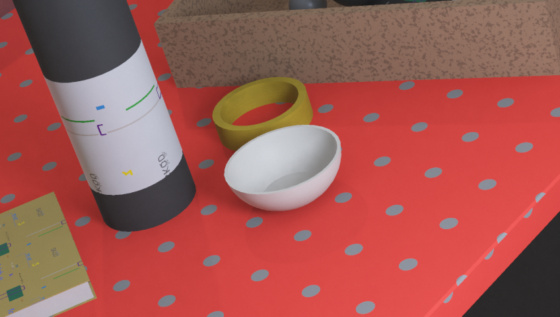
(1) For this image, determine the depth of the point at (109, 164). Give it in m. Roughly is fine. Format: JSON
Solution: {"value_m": 1.3}
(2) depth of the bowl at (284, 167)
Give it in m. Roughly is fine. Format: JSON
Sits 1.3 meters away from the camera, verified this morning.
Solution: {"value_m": 1.3}
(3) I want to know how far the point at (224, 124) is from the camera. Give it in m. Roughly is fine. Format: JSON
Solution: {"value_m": 1.4}
